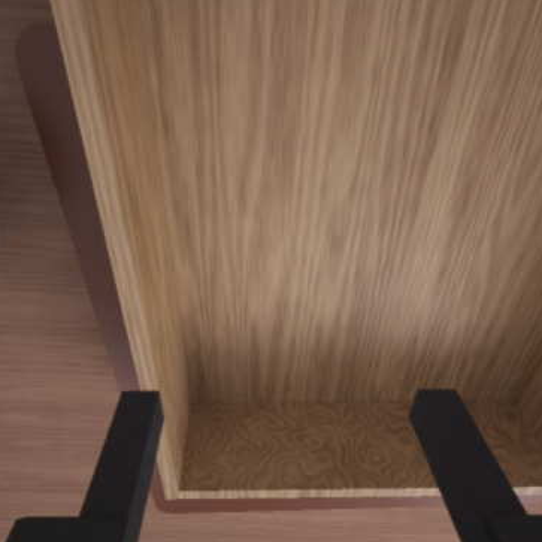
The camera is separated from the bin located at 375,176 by 165 mm.
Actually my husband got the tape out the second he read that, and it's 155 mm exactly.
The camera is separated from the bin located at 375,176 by 155 mm.
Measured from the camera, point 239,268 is 170 mm away.
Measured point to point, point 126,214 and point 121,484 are 64 mm apart.
